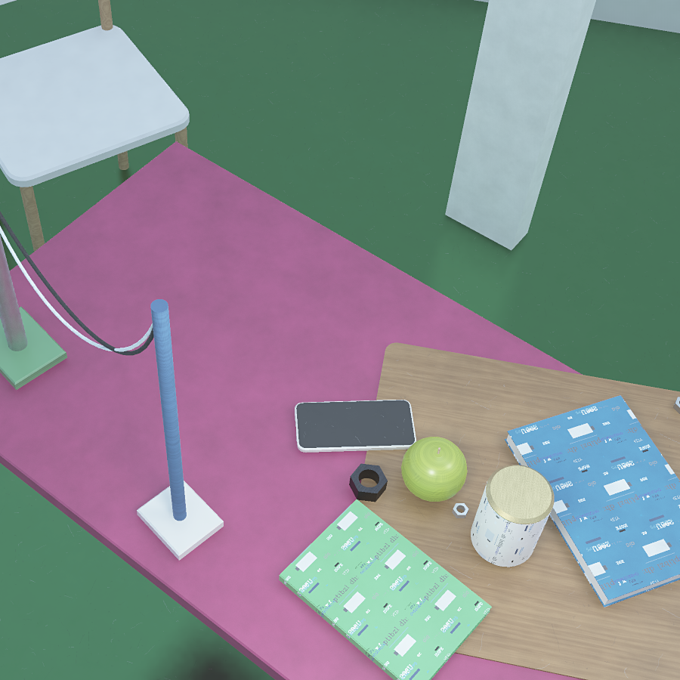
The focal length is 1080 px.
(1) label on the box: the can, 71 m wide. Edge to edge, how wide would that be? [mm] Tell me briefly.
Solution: About 71 mm, going by the photo. Is 71 m a typo?
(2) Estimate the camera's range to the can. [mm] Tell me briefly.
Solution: That's 1153 mm.
